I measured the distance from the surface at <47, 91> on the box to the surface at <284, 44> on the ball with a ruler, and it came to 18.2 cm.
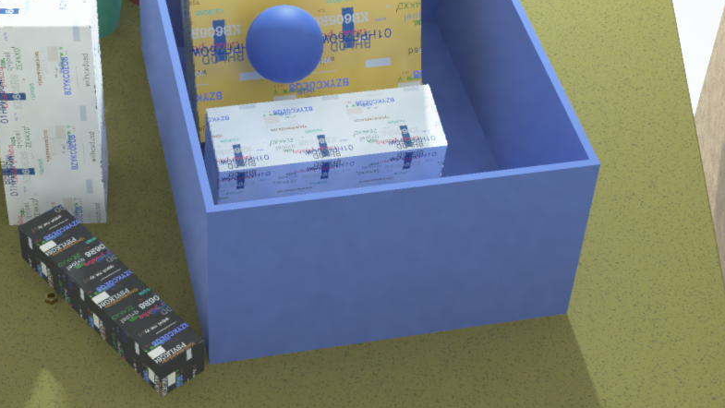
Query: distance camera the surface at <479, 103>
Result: 132.3 cm from the camera.
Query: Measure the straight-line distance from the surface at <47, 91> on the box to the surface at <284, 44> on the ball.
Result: I get 18.2 cm.
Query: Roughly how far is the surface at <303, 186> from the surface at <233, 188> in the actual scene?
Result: Straight line: 5.6 cm.
